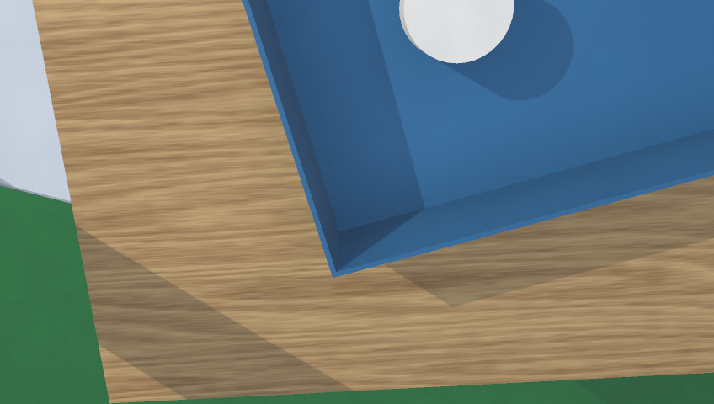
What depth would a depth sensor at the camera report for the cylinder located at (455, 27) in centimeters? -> Seen from the camera, the cylinder located at (455, 27) lies at a depth of 29.2 cm.
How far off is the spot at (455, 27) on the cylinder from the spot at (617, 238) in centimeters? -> Between the spot at (455, 27) on the cylinder and the spot at (617, 238), the distance is 15.7 cm.
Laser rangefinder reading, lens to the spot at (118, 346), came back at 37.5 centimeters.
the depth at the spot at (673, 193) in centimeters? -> The spot at (673, 193) has a depth from the camera of 34.8 cm.
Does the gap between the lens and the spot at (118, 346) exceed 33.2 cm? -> yep
